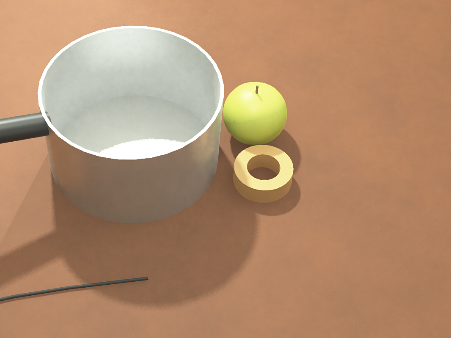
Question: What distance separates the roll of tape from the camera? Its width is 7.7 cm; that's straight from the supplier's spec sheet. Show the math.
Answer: Physical span = 7.7 cm (your figure)
Edge pixels: (233, 171), (292, 175)
Span in pixels = √((292 − 233)² + (175 − 171)²) = 59 px
Focal length ≈ 1040 px
Distance from the camera = focal length × physical span ÷ span in pixels = 1040 × 7.7 ÷ 59 = 135.7 cm
